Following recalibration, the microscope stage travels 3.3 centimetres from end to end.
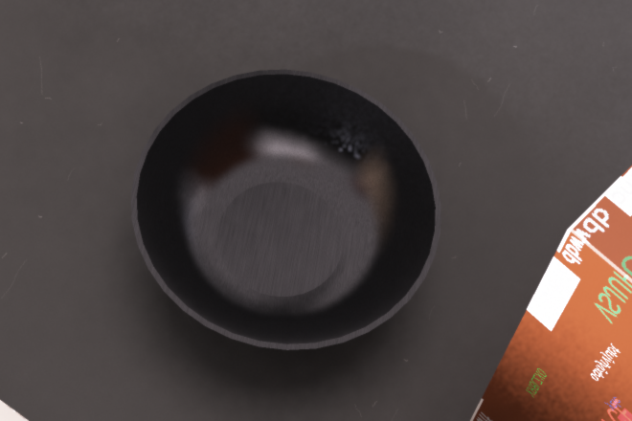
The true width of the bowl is 16 centimetres.
